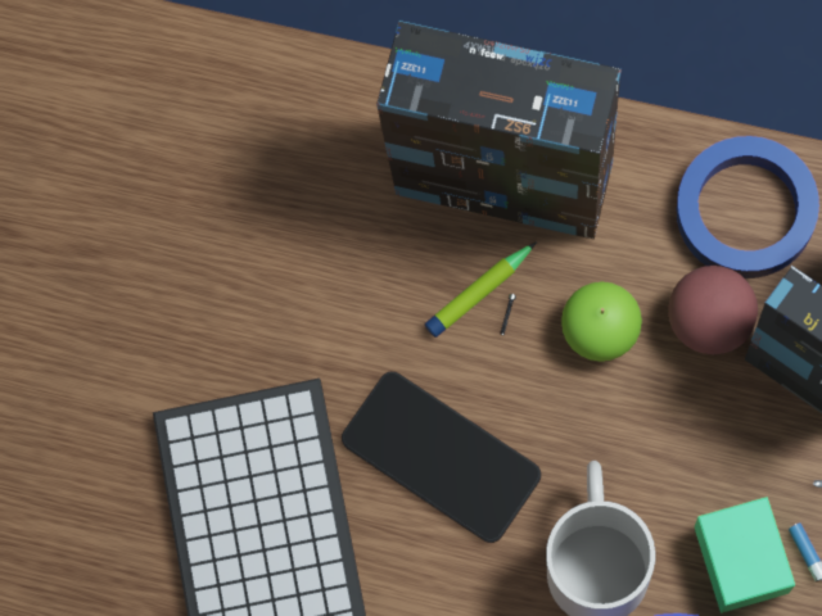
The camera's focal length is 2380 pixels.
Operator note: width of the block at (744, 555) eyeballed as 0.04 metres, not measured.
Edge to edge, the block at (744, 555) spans 0.06 metres.
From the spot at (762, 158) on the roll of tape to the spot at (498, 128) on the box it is 0.28 metres.
